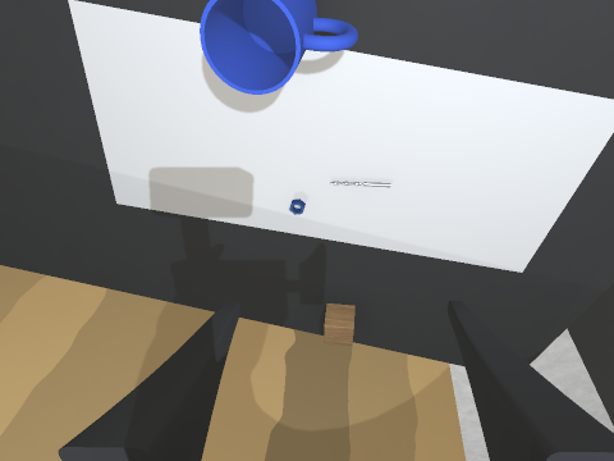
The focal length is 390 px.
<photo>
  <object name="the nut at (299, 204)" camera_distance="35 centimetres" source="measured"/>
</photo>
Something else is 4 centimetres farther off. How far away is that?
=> That would be 39 centimetres.
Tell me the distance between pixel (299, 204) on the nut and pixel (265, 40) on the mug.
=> I get 14 centimetres.
